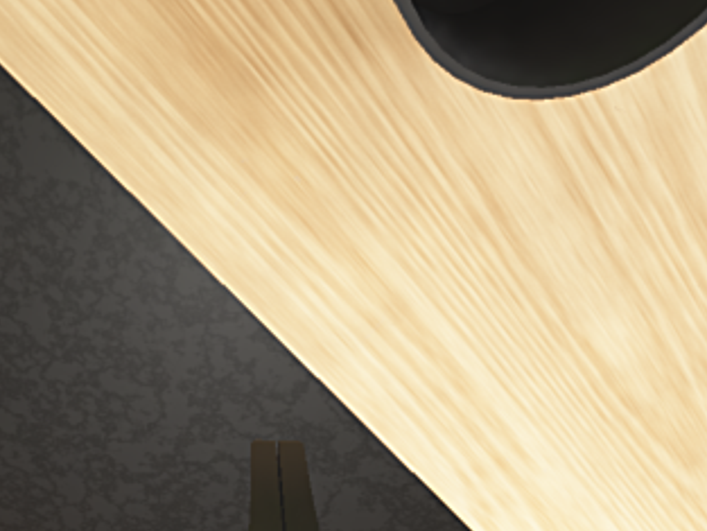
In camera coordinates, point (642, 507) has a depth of 14.6 inches.
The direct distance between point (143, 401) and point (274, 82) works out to 52 inches.
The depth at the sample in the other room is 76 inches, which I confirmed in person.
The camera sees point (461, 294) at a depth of 10.8 inches.
